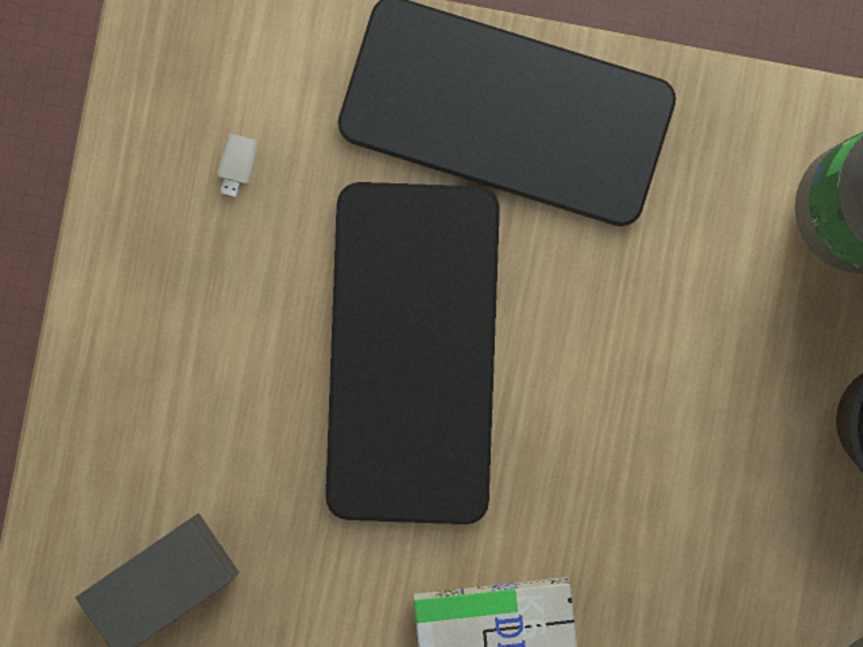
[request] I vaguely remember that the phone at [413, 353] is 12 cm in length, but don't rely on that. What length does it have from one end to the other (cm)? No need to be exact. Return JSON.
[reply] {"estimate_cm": 15}
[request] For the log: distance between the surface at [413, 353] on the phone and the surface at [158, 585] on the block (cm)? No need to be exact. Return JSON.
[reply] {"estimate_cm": 15}
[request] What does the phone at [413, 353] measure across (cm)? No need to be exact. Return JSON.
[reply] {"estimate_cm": 7}
